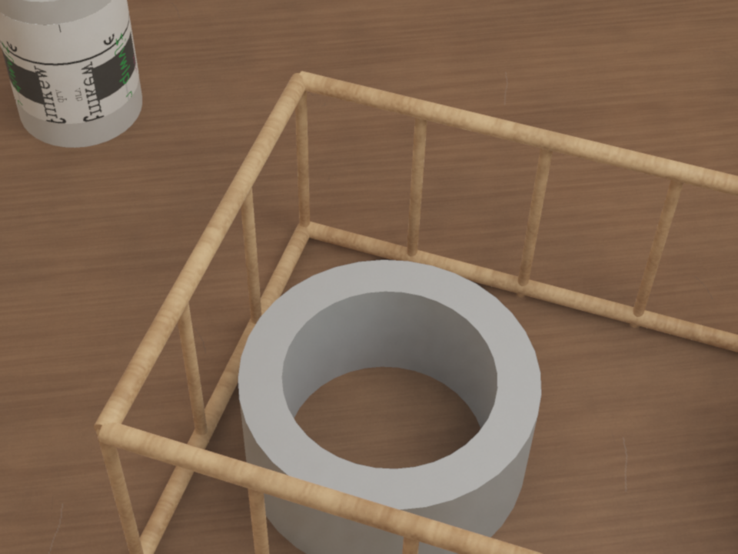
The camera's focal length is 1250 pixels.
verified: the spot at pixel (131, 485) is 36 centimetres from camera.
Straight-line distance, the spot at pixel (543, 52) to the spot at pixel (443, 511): 22.5 centimetres.
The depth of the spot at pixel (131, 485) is 36 centimetres.
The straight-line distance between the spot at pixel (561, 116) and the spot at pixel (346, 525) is 20 centimetres.
